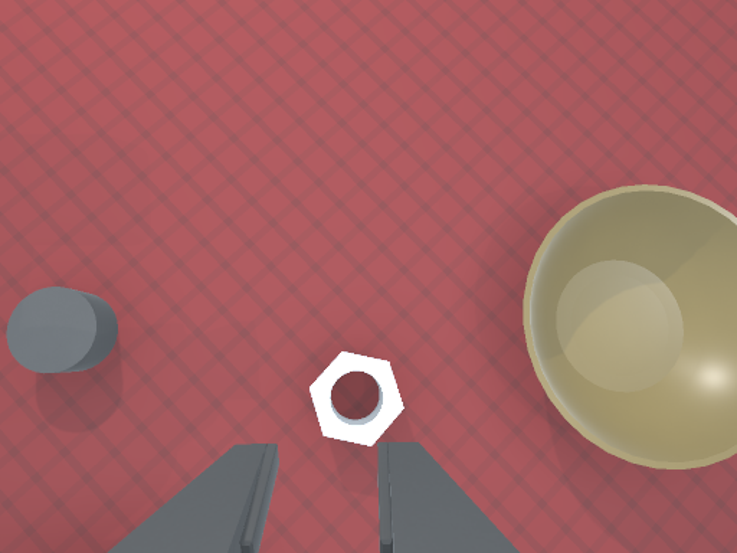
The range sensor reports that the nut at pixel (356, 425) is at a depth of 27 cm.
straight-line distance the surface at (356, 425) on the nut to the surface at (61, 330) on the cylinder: 17 cm
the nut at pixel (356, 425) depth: 27 cm
